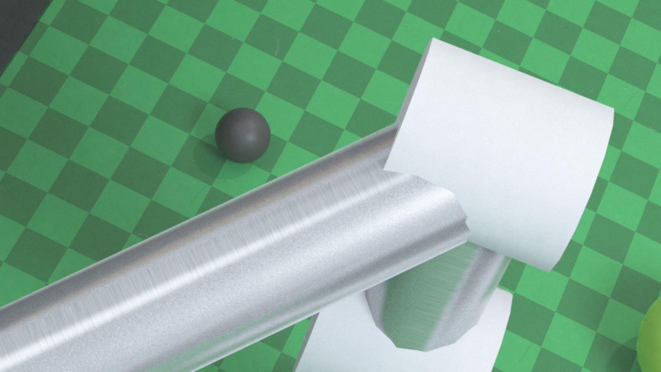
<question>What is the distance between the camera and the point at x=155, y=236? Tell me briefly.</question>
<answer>Roughly 34.8 inches.</answer>
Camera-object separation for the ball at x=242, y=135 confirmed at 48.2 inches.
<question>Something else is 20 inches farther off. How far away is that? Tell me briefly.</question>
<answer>It works out to 68.2 inches.</answer>
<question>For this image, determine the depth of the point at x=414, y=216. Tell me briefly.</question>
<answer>The depth is 34.2 inches.</answer>
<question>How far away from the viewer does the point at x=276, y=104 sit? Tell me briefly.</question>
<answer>The depth is 50.5 inches.</answer>
